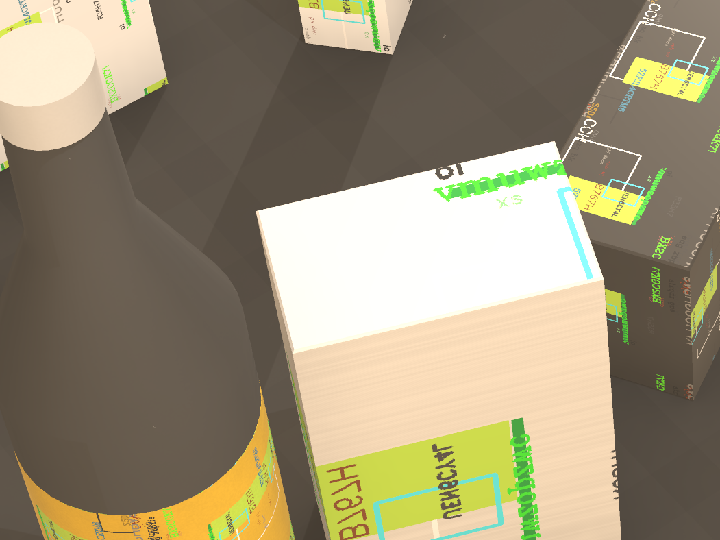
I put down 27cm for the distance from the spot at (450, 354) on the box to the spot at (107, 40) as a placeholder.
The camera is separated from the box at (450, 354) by 86.7cm.
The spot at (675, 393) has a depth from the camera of 102cm.
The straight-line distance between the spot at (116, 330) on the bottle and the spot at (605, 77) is 29.5cm.
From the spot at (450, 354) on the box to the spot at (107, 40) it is 29.8cm.
